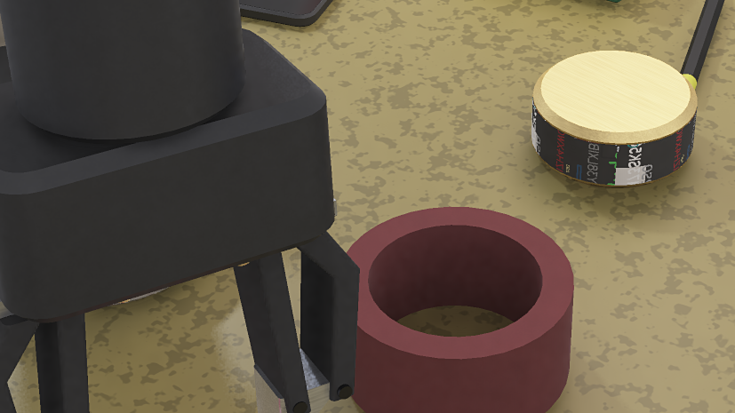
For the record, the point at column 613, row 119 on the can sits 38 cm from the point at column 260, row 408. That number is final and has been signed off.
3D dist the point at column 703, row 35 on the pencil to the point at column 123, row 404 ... 41 cm.
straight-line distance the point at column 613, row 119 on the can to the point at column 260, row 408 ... 38 cm.
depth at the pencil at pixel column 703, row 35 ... 97 cm.
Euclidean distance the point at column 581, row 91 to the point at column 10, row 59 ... 49 cm.
